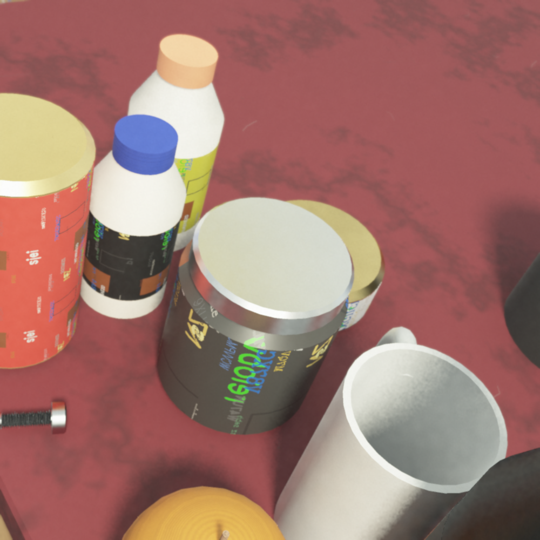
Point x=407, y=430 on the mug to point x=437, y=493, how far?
Roughly 78 mm.

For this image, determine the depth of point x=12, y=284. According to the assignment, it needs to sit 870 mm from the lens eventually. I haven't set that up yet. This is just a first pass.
Roughly 326 mm.

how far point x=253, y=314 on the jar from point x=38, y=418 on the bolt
117 mm

